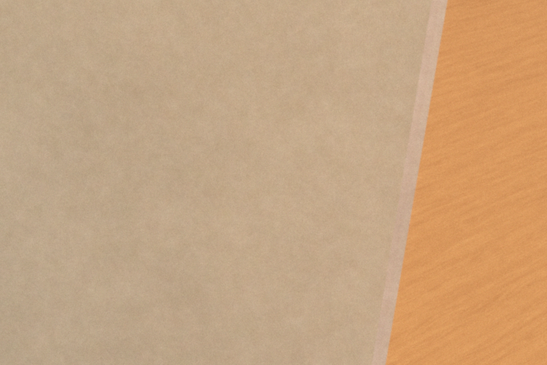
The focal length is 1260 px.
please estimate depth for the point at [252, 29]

About 25 cm

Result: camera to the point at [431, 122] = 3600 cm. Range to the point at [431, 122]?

I think there's been a mix-up: it looks like 275 cm, not 3600 cm.

